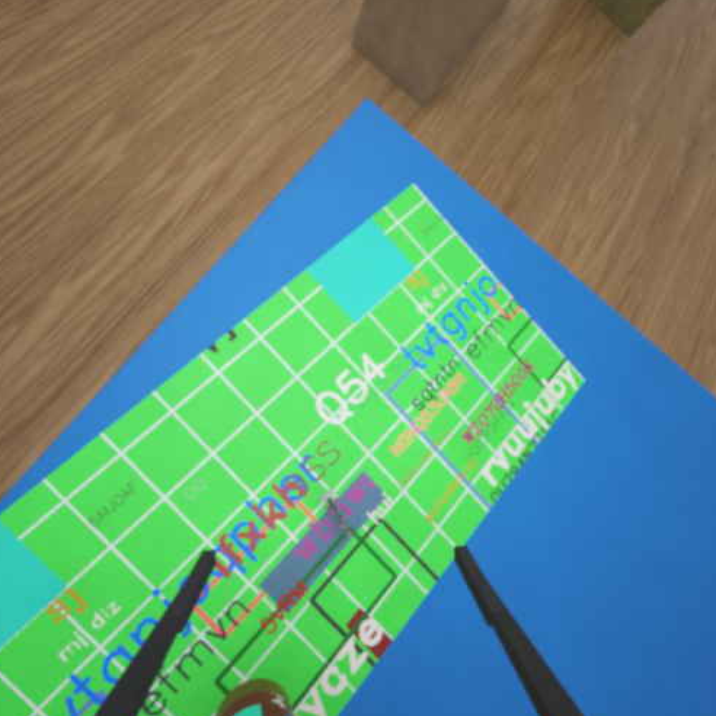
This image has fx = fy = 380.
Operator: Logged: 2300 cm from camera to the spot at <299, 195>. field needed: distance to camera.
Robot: That 2300 cm doesn't fit this picture. I'd estimate 34.9 cm.
